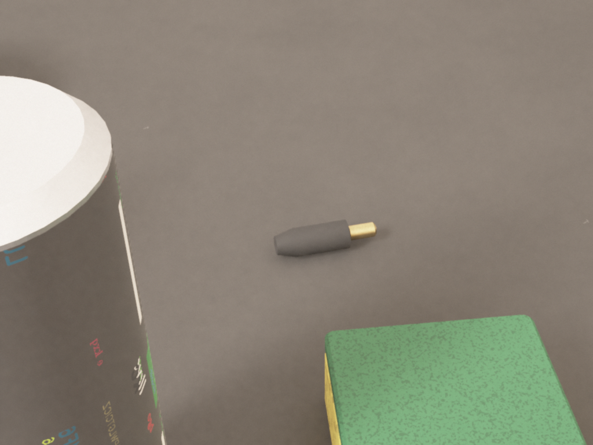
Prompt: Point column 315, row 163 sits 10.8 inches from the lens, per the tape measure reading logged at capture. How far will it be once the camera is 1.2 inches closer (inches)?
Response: 9.6 inches.

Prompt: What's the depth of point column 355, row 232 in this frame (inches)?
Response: 9.4 inches.

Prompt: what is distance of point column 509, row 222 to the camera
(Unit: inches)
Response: 9.8 inches.

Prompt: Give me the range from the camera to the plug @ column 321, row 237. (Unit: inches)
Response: 9.3 inches.

